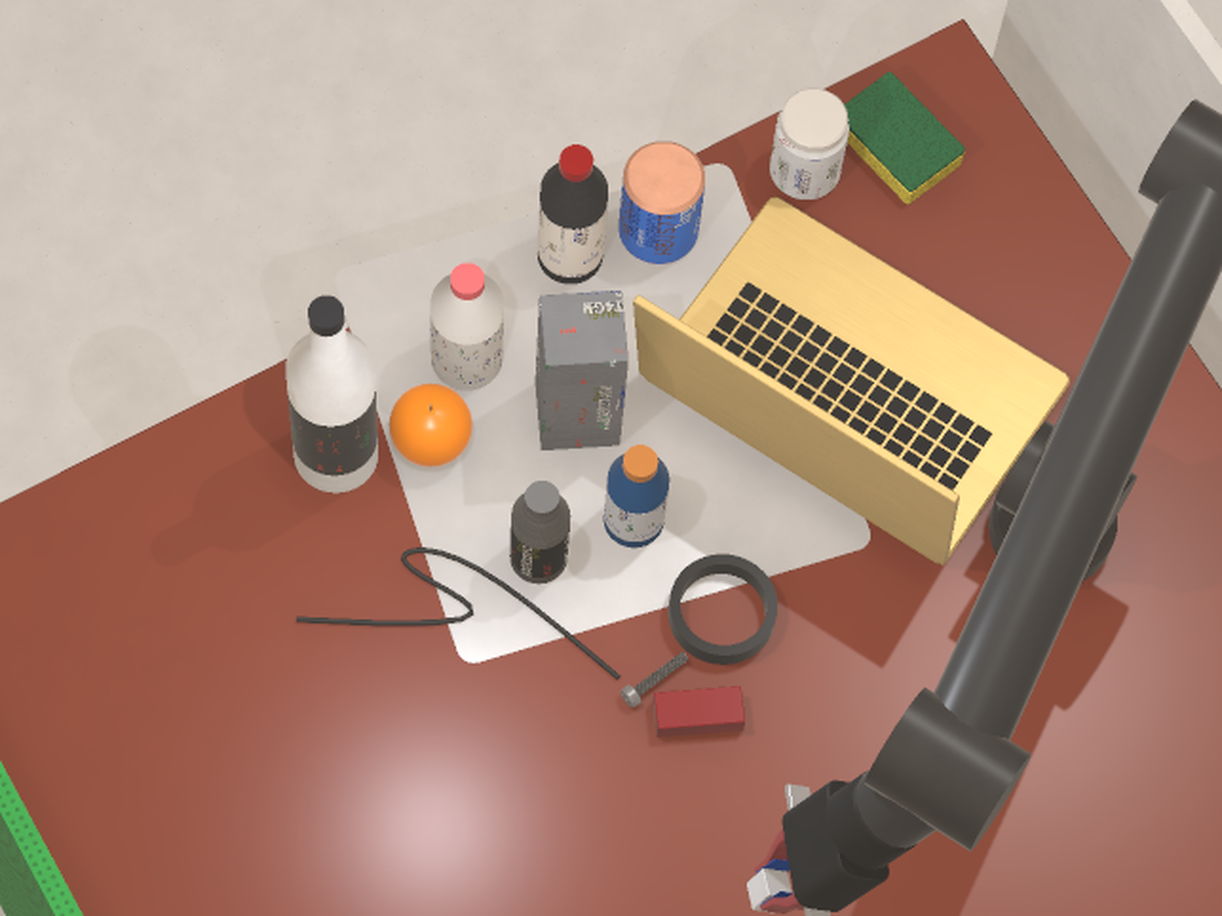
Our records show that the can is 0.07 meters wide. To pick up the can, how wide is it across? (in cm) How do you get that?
True size ≈ 7.0 cm (from the question)
There's nothing to calculate: the width is 7.0 cm.
